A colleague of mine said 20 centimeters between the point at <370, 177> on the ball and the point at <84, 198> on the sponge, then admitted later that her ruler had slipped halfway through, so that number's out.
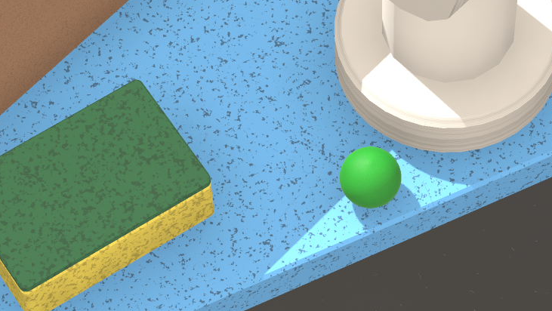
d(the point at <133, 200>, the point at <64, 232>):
4 centimeters
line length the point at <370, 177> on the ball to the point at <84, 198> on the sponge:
15 centimeters
